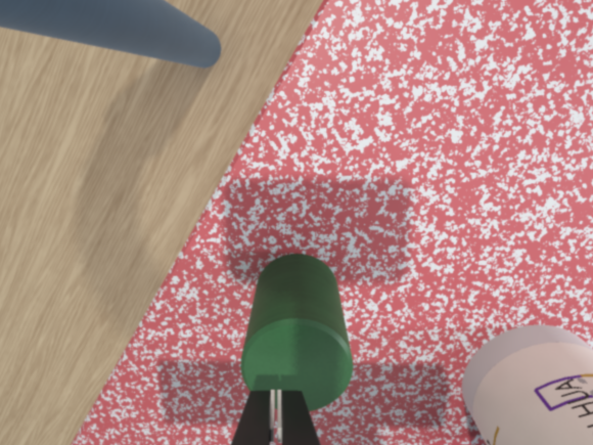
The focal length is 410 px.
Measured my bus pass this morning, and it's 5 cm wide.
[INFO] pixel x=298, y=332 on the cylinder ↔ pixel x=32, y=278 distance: 132 cm
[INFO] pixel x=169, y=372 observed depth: 22 cm
